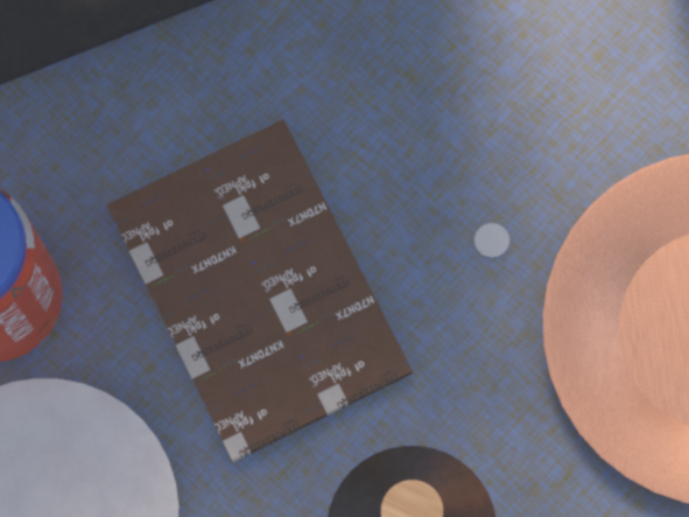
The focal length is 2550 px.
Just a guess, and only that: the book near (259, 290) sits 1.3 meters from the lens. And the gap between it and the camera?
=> 1.57 meters
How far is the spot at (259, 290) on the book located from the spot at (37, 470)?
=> 0.17 meters
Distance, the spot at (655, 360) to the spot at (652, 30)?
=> 0.21 meters
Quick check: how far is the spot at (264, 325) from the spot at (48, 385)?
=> 0.14 meters
